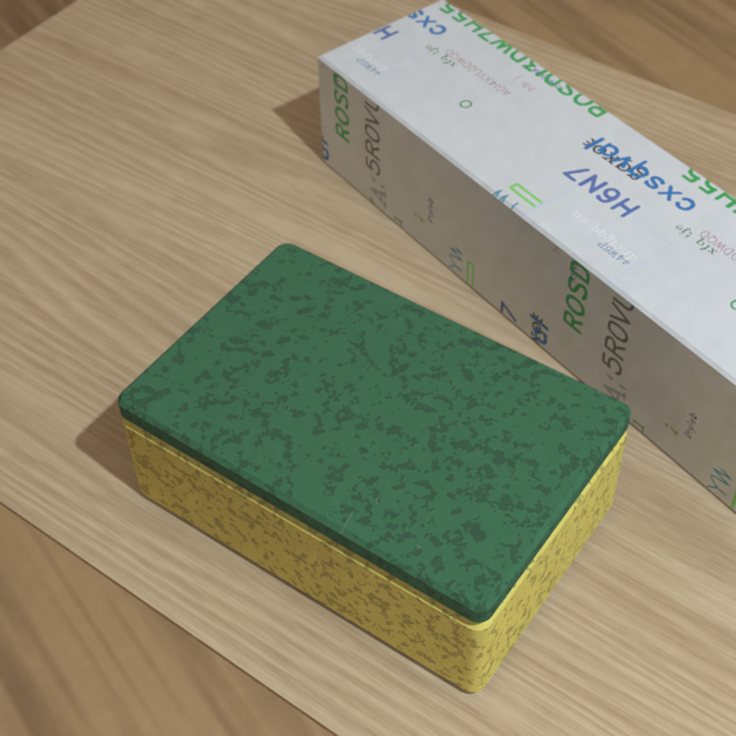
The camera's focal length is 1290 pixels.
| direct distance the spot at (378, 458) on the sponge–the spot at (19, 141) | 18.9 centimetres |
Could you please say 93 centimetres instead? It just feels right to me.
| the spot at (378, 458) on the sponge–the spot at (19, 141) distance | 18.9 centimetres |
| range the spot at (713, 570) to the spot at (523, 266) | 8.7 centimetres |
